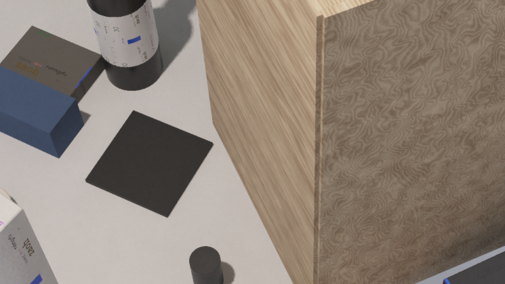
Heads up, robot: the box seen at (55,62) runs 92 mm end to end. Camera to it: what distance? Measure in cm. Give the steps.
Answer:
Real size ≈ 9.2 cm, as given
Edge pixels: (17, 44), (94, 81)
Apparent size = √((94 - 17)² + (81 - 44)²) = 85 px
Focal length ≈ 1020 px
Depth = focal length × real size / apparent size = 1020 × 9.2 / 85 = 110.4 cm
